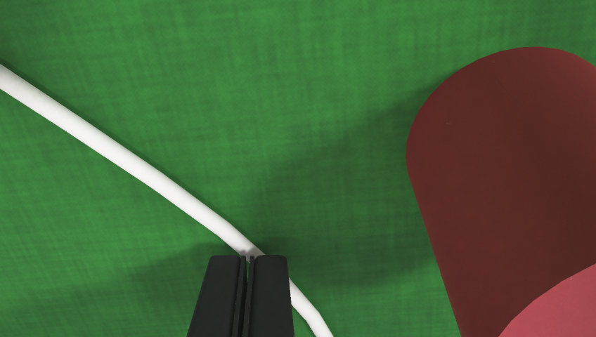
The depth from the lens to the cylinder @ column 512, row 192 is 7.6 centimetres.
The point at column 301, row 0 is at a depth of 10.1 centimetres.
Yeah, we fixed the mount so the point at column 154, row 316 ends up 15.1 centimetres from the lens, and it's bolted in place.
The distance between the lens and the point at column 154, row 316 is 15.1 centimetres.
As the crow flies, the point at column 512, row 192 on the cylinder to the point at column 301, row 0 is 5.4 centimetres.
